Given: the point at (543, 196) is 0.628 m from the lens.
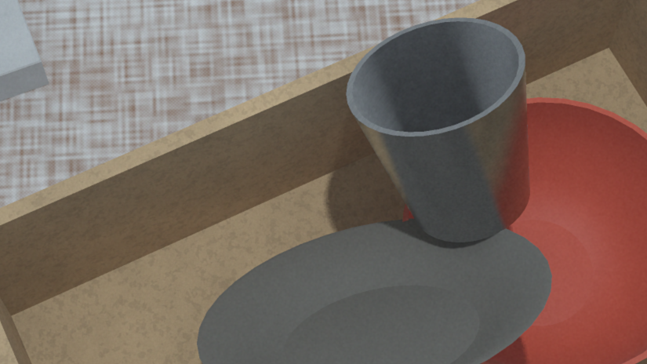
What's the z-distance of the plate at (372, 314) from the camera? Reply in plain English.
0.543 m from the camera.
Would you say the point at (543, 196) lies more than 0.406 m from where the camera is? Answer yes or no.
yes
